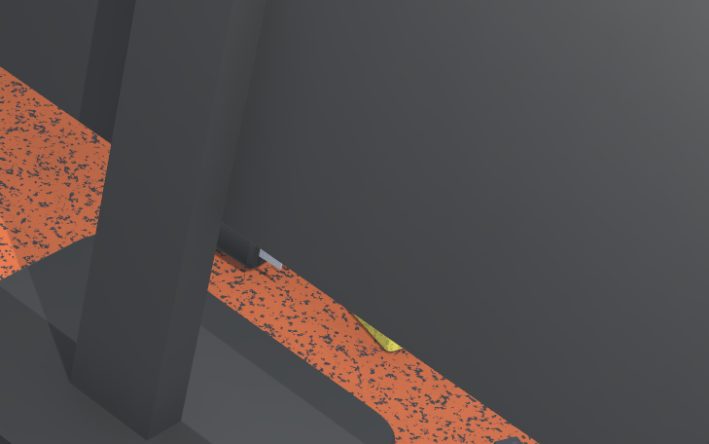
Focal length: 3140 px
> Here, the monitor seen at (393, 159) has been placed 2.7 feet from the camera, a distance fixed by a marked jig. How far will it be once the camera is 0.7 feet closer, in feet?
2 feet
